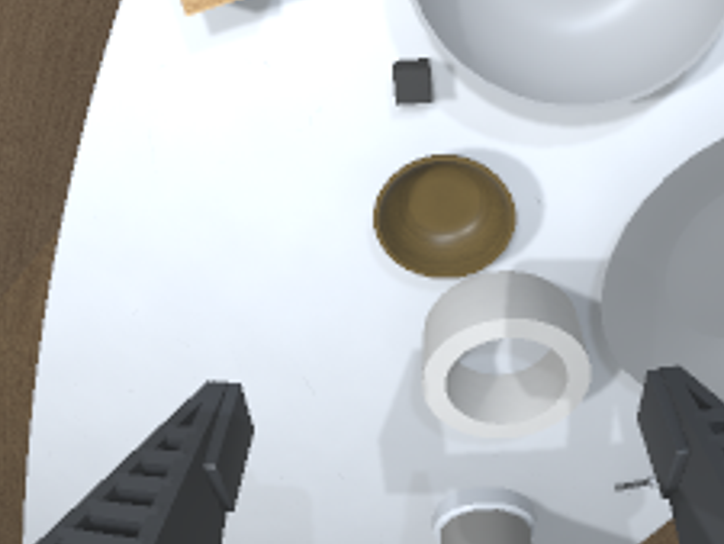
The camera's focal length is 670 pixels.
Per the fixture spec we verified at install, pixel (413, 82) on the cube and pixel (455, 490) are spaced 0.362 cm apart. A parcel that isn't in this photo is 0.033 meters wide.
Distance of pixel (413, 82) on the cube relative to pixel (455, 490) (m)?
0.362 cm can't be right. It looks like about 0.362 meters.

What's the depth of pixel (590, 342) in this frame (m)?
0.44 meters

